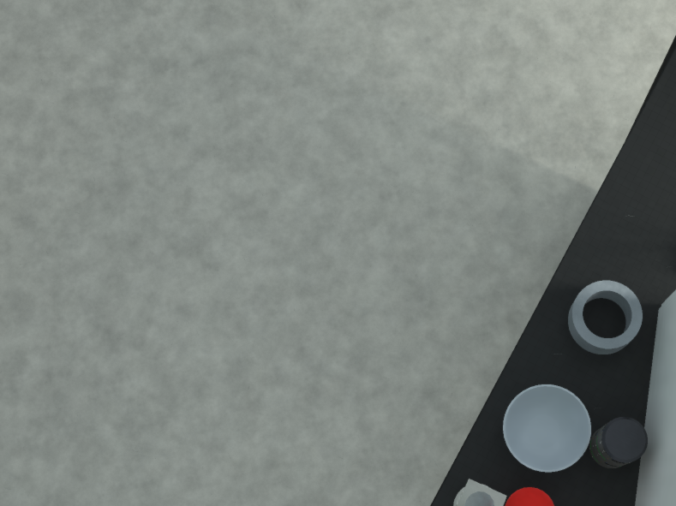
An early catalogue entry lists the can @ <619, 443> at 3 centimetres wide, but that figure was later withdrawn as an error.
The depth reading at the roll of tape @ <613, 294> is 153 centimetres.
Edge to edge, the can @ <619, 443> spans 6 centimetres.
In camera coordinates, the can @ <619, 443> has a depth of 139 centimetres.
